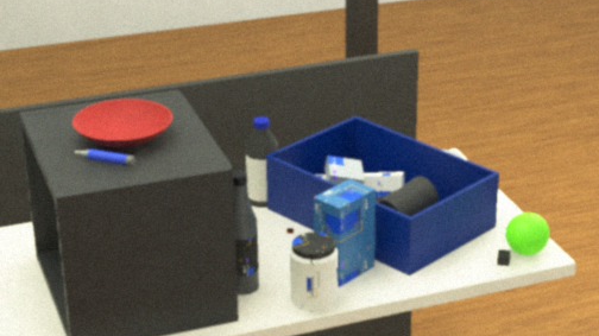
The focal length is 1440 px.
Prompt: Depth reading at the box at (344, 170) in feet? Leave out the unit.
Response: 9.2

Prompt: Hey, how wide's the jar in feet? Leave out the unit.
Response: 0.3

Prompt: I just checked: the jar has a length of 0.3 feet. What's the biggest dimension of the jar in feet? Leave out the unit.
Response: 0.3

